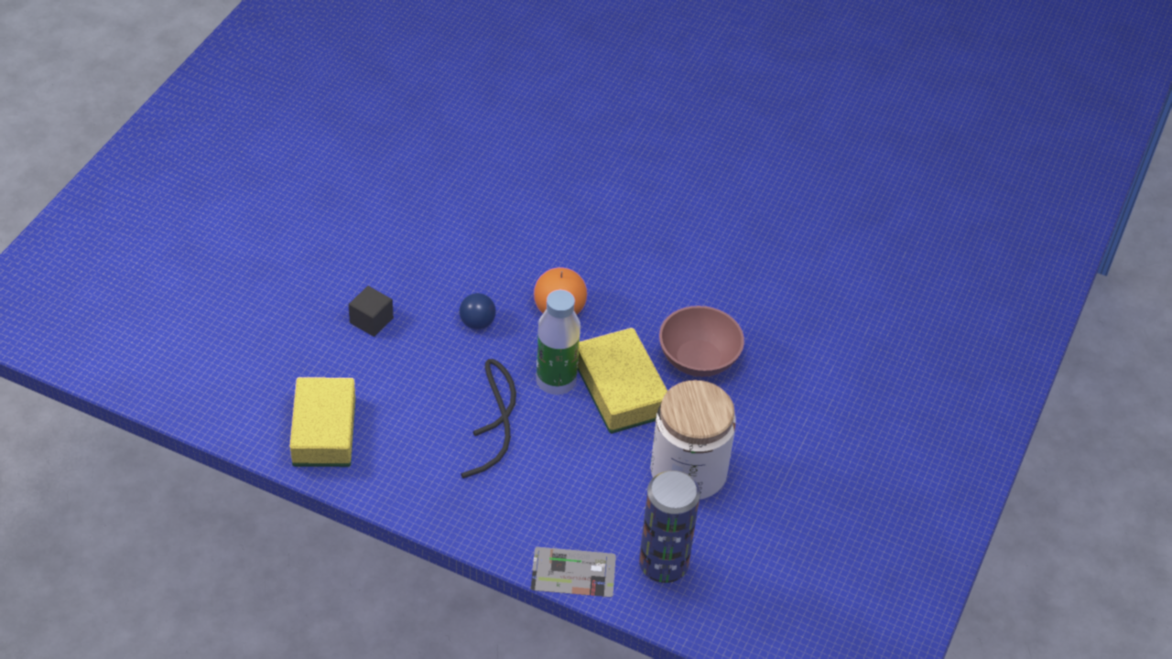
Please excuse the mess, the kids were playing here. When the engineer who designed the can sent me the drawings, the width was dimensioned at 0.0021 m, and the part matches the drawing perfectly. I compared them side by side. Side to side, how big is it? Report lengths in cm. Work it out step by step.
0.0021 m can't be right, so I'll go by the picture.
Depth ≈ 187.6 cm
Edges: (644, 522), (694, 530)
Size in the image = sqrt((694 - 644)^2 + (530 - 522)^2) = 51 px
Focal length ≈ 1860 px
Real size = depth * size in the image / focal length = 187.6 * 51 / 1860 = 5.1 cm
